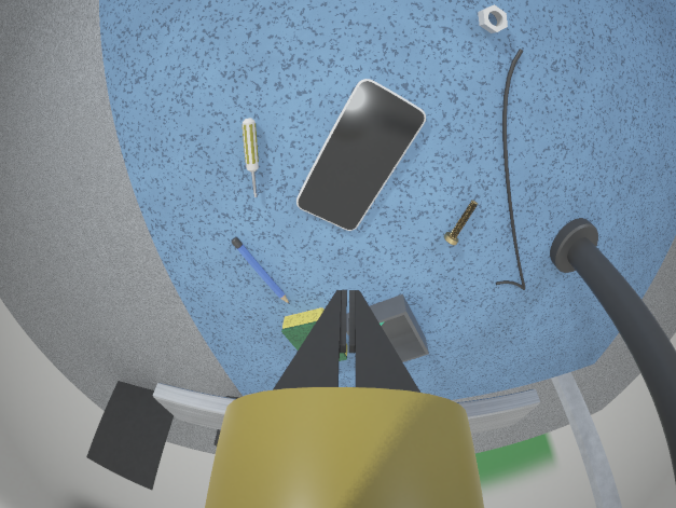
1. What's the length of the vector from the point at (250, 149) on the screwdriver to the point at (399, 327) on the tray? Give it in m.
around 0.334 m
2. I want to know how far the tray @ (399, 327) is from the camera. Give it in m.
around 0.434 m
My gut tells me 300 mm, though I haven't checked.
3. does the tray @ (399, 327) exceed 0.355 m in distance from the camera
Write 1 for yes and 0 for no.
1
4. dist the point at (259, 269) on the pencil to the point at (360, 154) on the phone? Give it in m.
around 0.196 m
